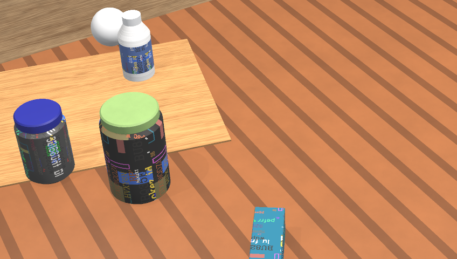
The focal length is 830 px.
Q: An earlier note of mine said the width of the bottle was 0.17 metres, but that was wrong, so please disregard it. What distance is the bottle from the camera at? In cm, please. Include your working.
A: Physical size ≈ 5.1 cm
Edges: (119, 47), (151, 43)
Apparent size = √((151 - 119)² + (47 - 43)²) = 32 px
Distance from the camera = focal length × physical size / apparent size = 830 × 5.1 / 32 = 132.3 cm
